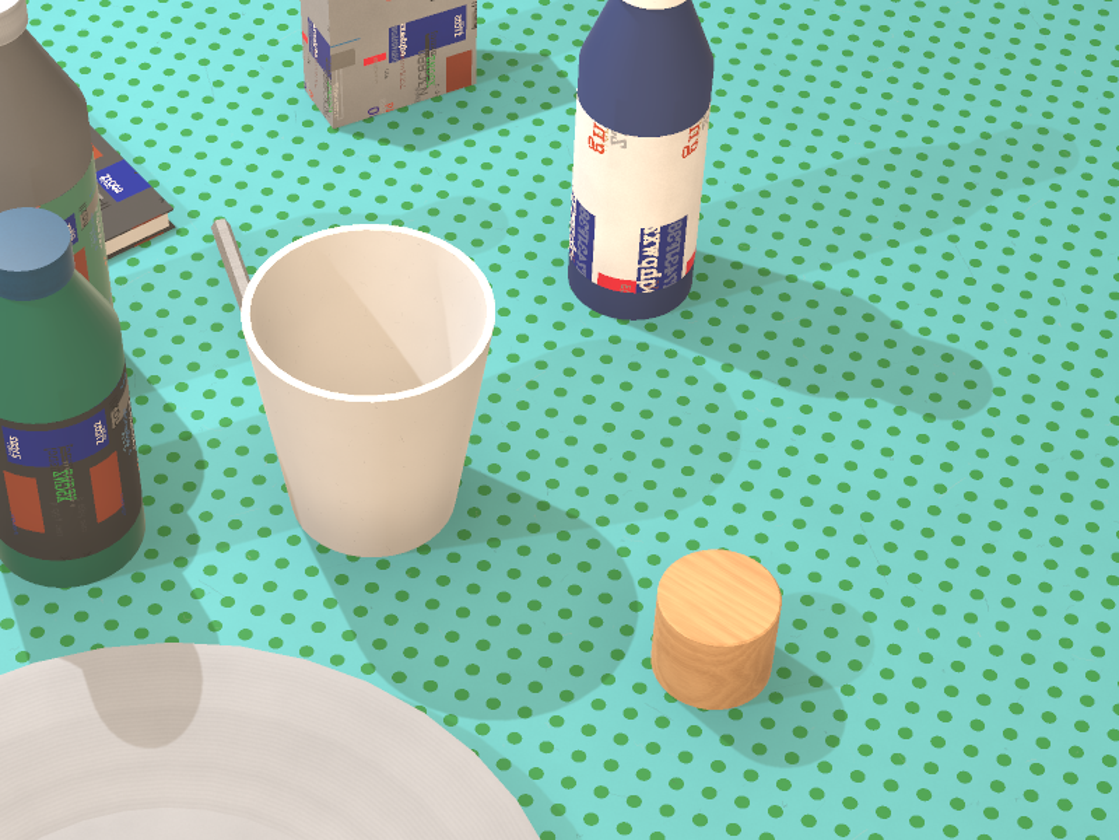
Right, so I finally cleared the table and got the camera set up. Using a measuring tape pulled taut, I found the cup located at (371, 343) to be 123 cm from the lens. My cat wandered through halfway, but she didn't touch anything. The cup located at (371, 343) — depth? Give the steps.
Depth ≈ 123.0 cm (from the question)
No estimate is needed, so the answer is 123.0 cm.
